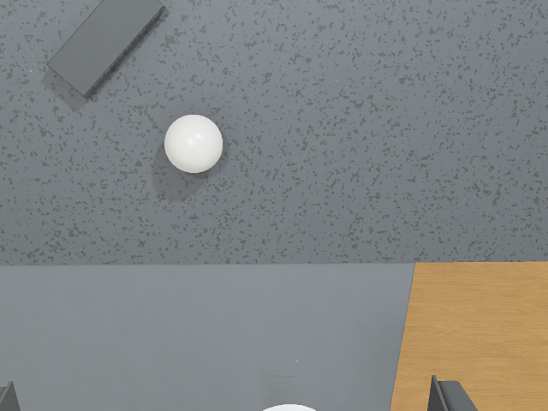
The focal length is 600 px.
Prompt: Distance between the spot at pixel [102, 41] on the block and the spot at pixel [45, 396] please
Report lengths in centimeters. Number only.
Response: 28

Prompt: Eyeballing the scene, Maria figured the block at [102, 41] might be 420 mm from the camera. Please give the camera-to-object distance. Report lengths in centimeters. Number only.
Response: 38.7

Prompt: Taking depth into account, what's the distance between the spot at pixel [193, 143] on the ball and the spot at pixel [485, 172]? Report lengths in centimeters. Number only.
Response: 22.9

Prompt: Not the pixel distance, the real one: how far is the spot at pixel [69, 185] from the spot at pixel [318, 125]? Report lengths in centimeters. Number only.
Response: 18.5

